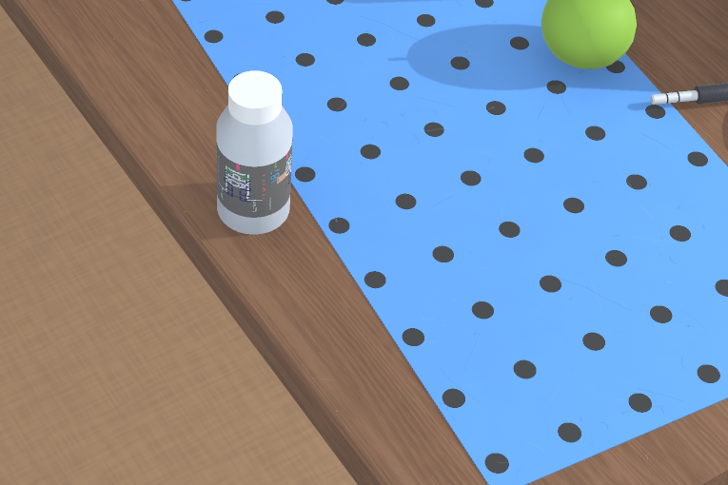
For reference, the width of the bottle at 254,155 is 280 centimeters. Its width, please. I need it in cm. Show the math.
280 centimeters can't be right, so I'll go by the picture.
Distance: about 100.8 cm
Edge pixels: (217, 151), (291, 153)
Size in pixels = sqrt((291 - 217)^2 + (153 - 151)^2) = 74 px
Focal length: about 1780 px
Real size = distance * size in pixels / focal length = 100.8 * 74 / 1780 = 4.2 cm
